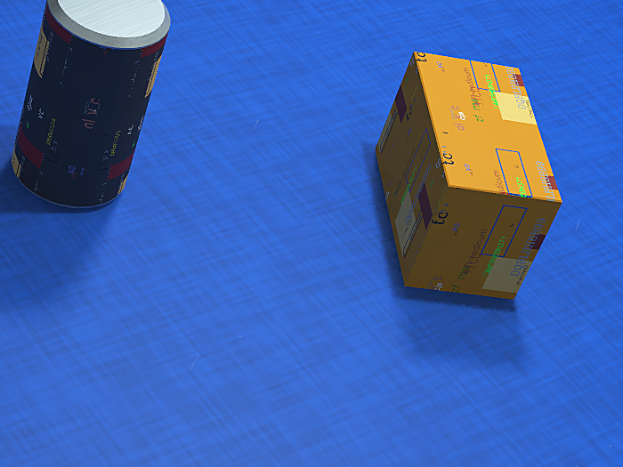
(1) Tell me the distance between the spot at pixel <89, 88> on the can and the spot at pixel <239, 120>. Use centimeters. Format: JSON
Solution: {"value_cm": 17.8}
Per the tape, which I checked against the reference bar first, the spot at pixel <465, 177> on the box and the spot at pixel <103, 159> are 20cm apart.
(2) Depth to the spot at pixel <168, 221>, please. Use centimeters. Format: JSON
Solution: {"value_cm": 99.8}
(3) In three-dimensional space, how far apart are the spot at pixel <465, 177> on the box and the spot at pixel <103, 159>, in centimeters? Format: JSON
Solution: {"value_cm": 20}
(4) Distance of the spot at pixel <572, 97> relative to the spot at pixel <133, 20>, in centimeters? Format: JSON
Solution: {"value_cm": 39.8}
